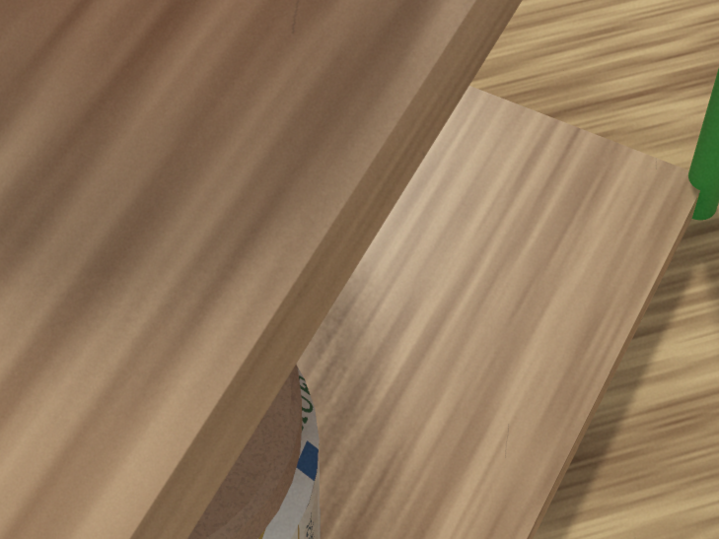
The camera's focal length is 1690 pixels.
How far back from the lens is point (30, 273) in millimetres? 169 millimeters
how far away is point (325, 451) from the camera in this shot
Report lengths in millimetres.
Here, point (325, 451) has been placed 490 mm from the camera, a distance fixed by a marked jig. 490 millimeters
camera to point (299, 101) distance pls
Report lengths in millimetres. 179 millimeters
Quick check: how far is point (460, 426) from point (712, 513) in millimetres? 78 millimeters
